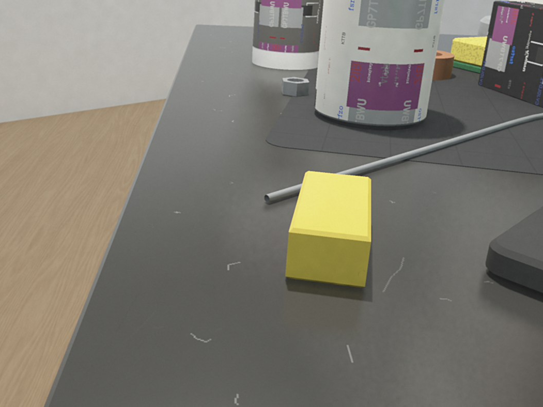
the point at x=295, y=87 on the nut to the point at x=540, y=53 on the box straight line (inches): 7
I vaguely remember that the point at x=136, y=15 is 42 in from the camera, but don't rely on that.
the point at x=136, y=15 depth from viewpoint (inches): 141
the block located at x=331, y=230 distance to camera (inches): 8
